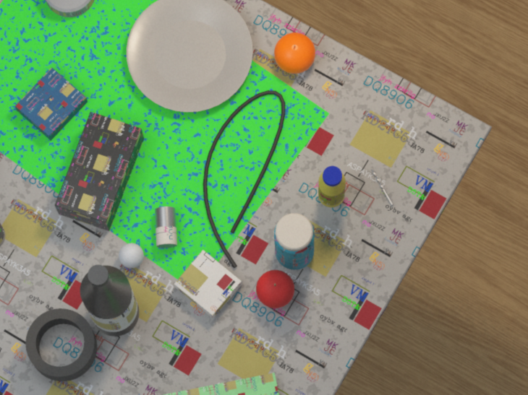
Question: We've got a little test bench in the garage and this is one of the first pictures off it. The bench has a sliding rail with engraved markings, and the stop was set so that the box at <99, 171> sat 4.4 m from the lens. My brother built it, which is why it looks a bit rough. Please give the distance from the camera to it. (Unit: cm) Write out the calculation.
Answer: Depth ≈ 440.0 cm (given)
So the depth is 440.0 cm.
